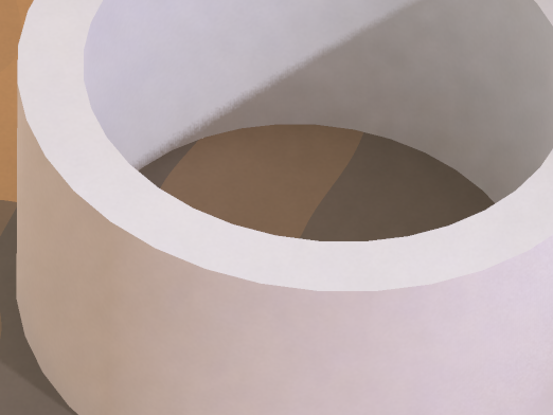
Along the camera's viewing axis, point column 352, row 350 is 50 cm out.
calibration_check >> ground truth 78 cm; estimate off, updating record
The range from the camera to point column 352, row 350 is 78 cm.
